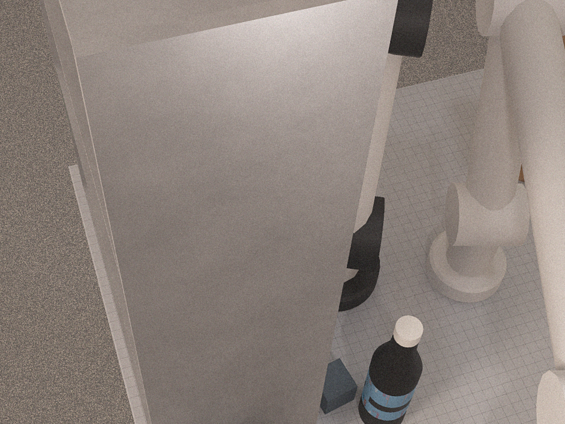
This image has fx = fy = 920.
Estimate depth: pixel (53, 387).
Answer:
217.1 centimetres.
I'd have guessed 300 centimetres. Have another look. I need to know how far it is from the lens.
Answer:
217.1 centimetres.
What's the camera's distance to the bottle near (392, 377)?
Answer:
104.5 centimetres.
